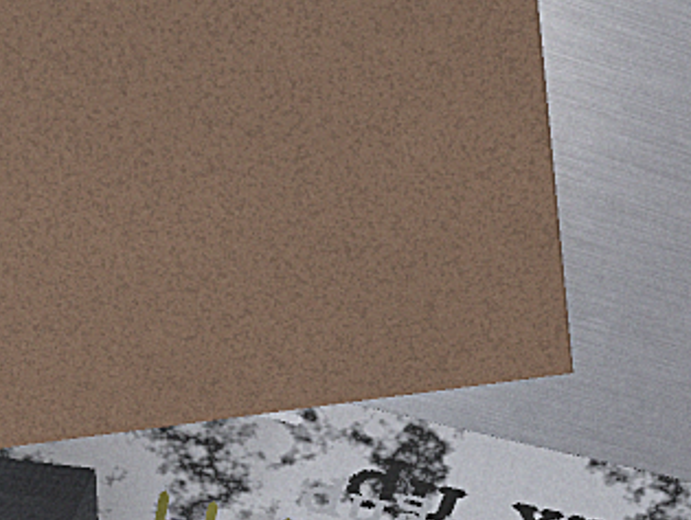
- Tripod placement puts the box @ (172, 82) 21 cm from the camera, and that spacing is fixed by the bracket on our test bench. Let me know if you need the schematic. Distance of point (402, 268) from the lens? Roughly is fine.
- 23 cm
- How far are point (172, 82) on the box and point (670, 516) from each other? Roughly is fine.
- 21 cm
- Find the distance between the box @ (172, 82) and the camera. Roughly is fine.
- 21 cm
